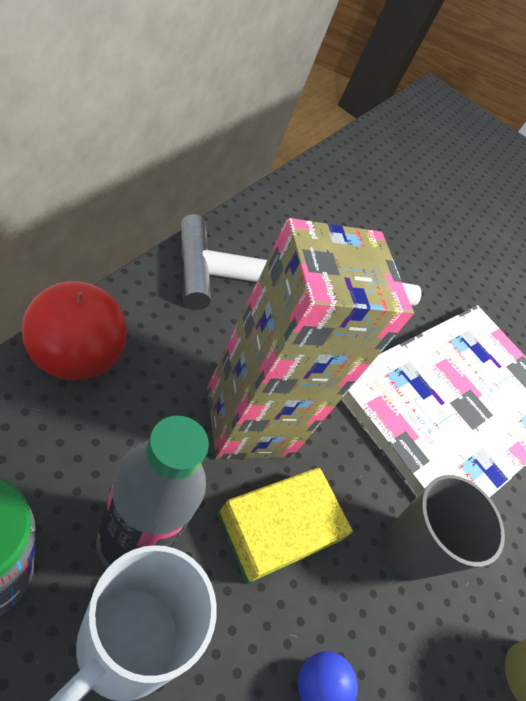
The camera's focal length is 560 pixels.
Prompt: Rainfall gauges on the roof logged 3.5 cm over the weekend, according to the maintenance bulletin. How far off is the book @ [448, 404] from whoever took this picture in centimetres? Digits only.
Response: 57

